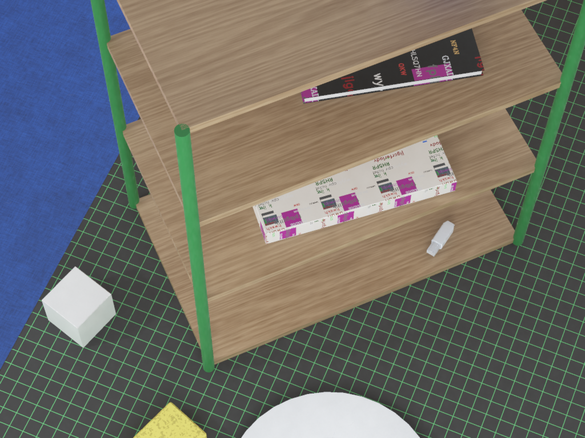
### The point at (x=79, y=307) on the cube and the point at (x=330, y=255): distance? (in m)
approx. 0.33 m

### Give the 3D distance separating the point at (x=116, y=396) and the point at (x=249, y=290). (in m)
approx. 0.21 m

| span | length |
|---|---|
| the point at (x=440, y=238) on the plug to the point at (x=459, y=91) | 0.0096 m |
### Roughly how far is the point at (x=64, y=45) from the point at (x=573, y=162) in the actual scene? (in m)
approx. 1.42 m

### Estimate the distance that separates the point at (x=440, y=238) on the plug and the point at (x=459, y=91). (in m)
About 0.35 m, going by the photo. Is 0.0096 m a typo?

